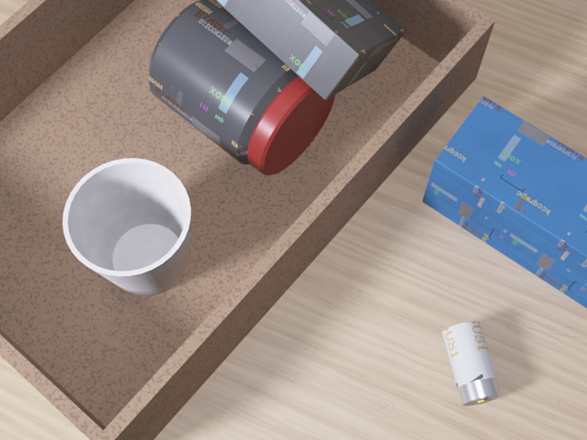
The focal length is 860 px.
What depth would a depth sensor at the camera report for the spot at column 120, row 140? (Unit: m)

Measured from the camera, the spot at column 120, row 140 is 0.645 m away.

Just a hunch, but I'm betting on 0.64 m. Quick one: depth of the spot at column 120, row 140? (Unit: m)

The spot at column 120, row 140 is at a depth of 0.645 m.

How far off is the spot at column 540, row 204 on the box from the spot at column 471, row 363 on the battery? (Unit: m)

A straight line from the spot at column 471, row 363 on the battery to the spot at column 540, row 204 on the box would be 0.111 m long.

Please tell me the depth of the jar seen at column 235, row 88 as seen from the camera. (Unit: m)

The depth of the jar seen at column 235, row 88 is 0.565 m.

